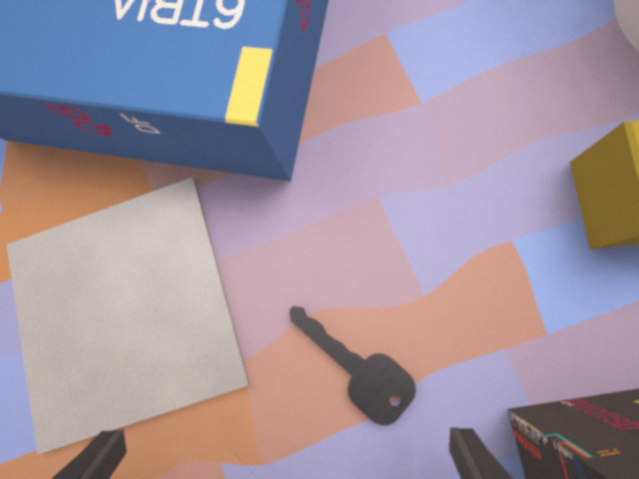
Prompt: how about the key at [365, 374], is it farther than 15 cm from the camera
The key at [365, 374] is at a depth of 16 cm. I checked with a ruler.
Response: yes

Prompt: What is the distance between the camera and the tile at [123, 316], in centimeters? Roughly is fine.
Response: 18 cm

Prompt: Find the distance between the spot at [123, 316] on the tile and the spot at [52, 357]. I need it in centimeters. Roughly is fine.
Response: 4 cm

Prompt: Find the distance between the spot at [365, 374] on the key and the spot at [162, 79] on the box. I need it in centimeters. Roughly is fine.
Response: 14 cm

